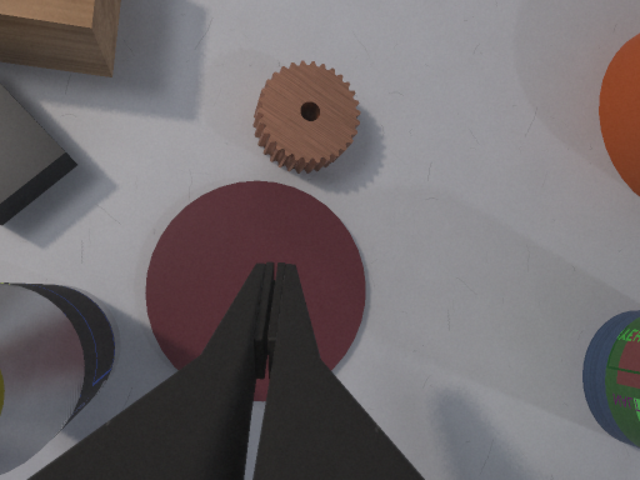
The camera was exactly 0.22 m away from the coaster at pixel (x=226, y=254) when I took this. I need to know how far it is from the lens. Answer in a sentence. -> The distance between the lens and the coaster at pixel (x=226, y=254) is 0.22 m.
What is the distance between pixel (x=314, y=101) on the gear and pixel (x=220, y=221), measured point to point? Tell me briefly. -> Straight-line distance, pixel (x=314, y=101) on the gear to pixel (x=220, y=221): 0.061 m.
